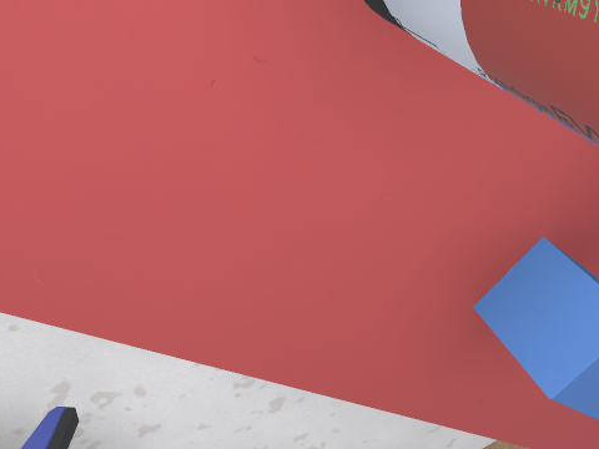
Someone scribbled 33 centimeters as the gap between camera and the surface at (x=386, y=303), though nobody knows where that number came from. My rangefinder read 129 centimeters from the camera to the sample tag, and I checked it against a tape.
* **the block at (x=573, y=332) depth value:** 16 centimeters
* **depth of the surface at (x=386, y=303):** 17 centimeters
